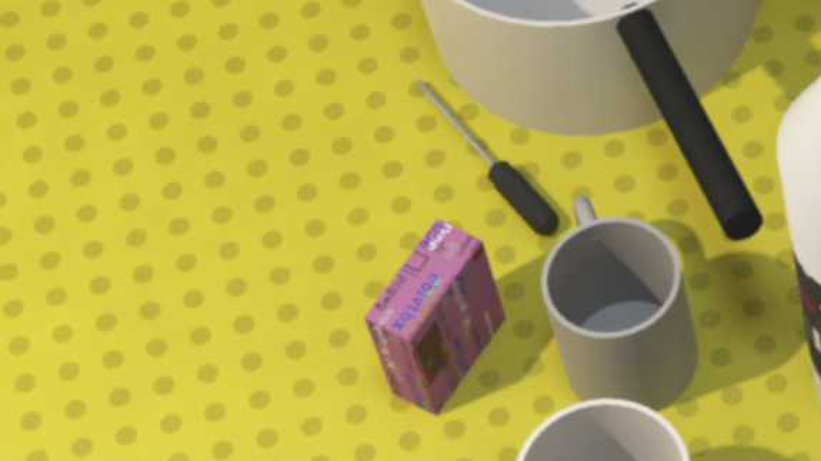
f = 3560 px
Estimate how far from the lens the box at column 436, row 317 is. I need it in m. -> 1.9
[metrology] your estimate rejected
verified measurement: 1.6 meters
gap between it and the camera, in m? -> 1.6
